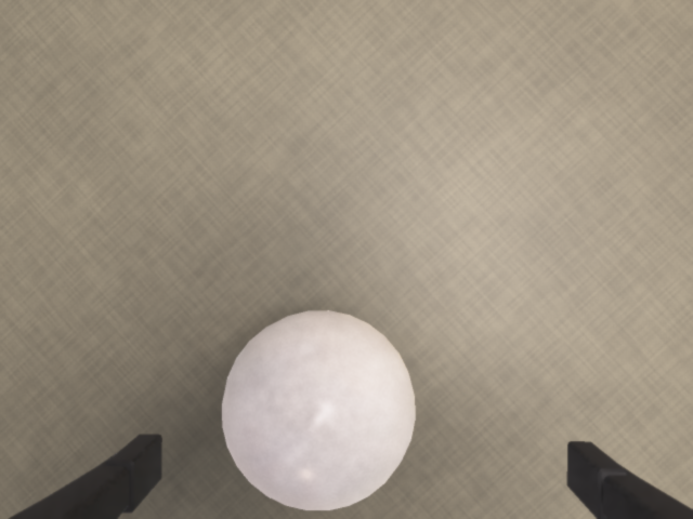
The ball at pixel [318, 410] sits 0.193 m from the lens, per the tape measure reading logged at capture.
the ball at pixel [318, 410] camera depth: 0.193 m
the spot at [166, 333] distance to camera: 0.281 m
